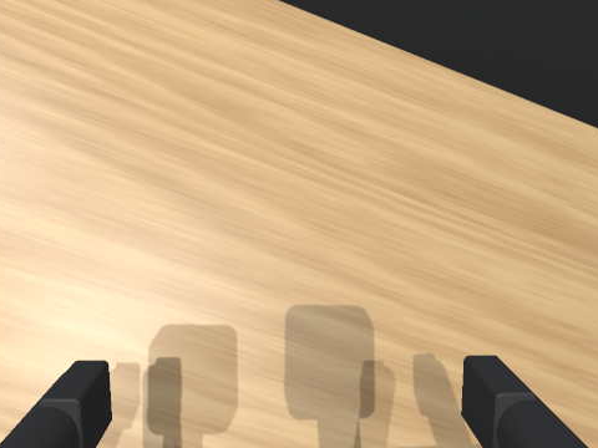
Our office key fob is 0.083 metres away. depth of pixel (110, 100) 0.245 metres.
